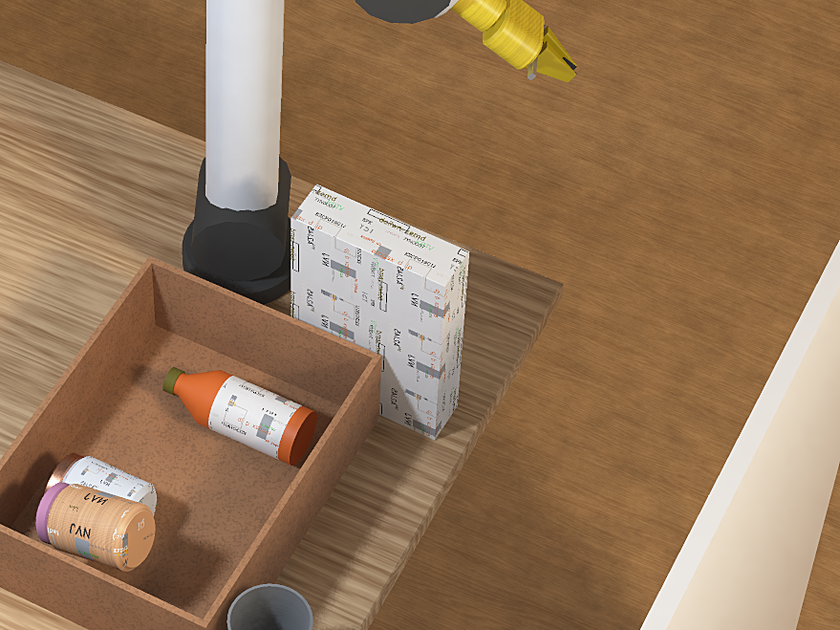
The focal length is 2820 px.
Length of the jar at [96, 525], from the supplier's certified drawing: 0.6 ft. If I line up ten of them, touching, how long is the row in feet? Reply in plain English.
Going by the figure you gave, it's 6 ft.
